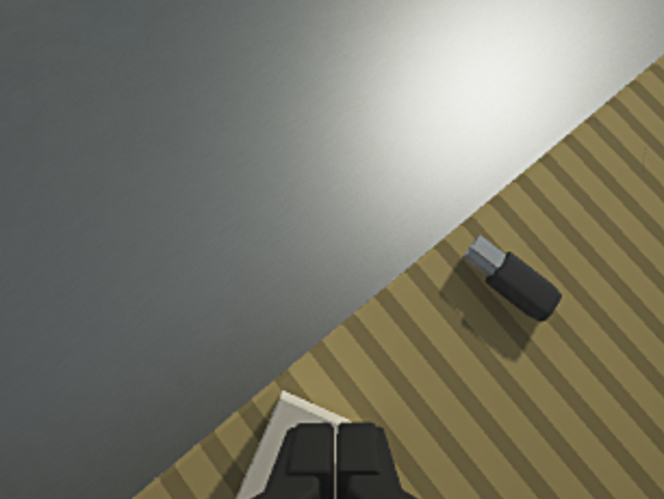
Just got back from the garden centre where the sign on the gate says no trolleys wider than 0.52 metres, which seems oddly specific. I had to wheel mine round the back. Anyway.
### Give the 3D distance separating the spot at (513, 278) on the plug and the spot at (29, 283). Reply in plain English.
In the real scene, the spot at (513, 278) on the plug and the spot at (29, 283) are separated by 1.158 metres, point to point.

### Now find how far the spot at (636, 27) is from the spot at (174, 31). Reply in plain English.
The vector from the spot at (174, 31) to the spot at (636, 27) has a length of 1.34 metres.

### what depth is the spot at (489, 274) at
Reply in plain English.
The depth of the spot at (489, 274) is 0.22 metres.

